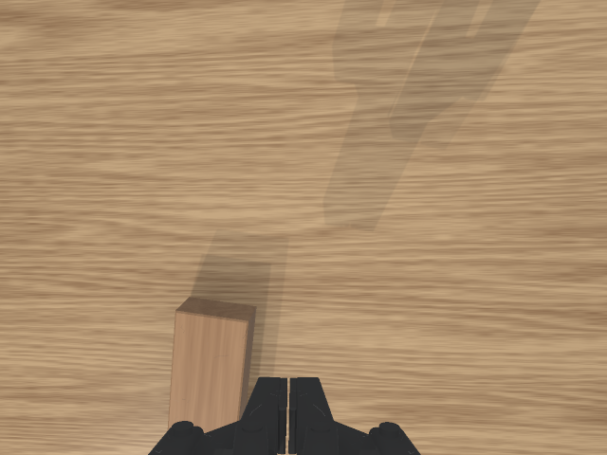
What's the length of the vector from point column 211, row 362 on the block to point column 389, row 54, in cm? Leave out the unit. 13.2
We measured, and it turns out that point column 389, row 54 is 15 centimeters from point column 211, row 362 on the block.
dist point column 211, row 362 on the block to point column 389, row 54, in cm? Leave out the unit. 15
